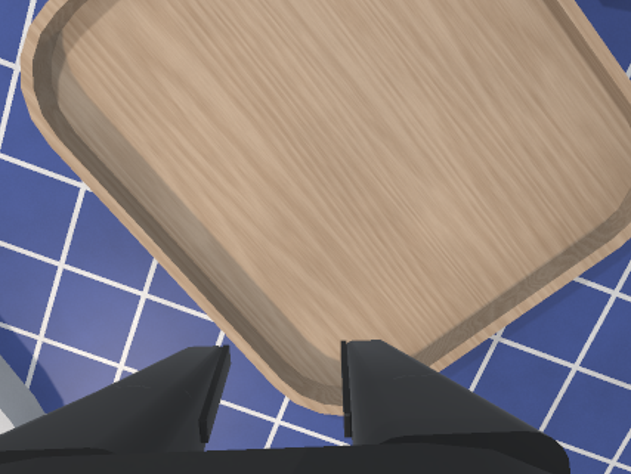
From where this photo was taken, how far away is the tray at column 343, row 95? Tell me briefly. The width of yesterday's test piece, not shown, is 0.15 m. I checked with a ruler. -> Approximately 0.243 m.
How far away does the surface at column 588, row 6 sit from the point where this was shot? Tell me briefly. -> Estimated at 0.23 m.
